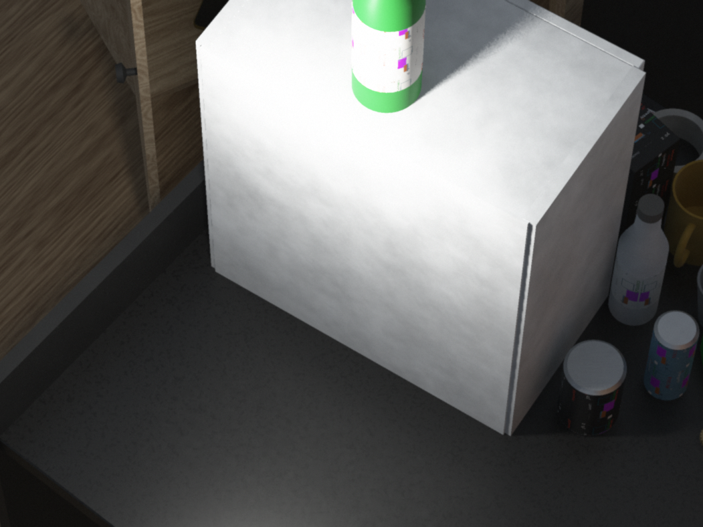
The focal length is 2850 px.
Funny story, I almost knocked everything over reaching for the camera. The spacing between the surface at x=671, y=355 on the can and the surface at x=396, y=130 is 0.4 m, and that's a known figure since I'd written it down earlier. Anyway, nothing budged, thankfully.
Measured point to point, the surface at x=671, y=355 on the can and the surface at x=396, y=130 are 0.4 m apart.
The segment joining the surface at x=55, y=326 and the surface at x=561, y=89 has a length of 0.55 m.
